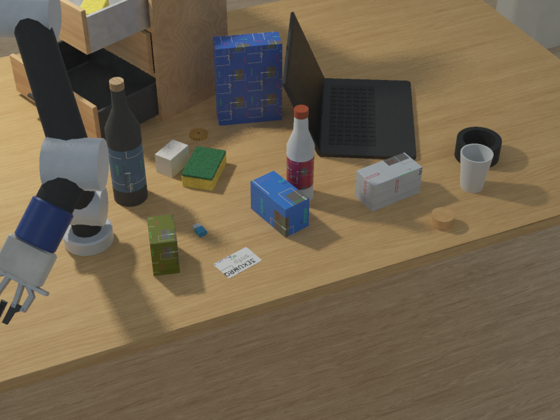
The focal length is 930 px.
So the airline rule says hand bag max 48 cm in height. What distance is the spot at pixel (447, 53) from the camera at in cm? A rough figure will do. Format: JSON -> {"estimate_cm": 258}
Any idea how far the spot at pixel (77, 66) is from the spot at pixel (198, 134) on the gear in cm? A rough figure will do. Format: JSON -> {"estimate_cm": 47}
